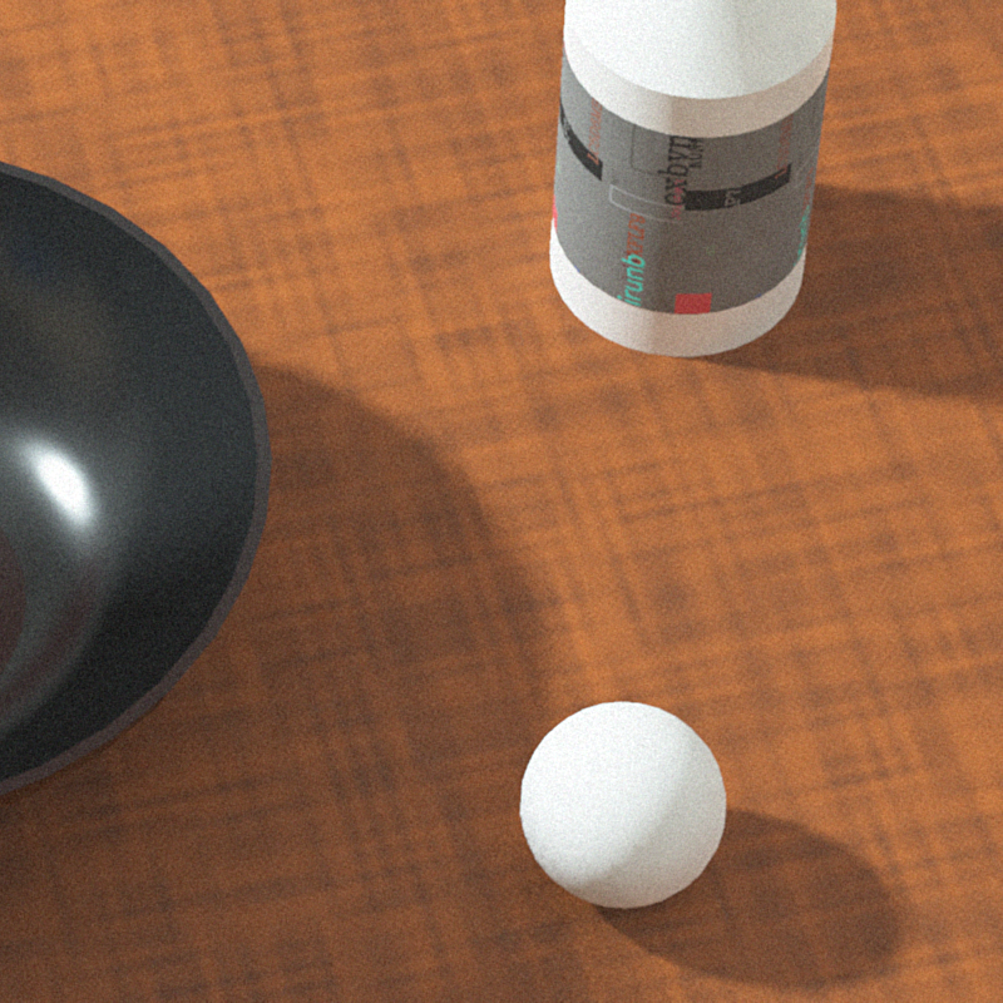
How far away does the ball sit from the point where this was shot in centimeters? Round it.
97 cm from the camera.

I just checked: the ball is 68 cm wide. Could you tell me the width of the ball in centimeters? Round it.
Roughly 4 cm. The 68 cm figure must have the wrong number or unit.

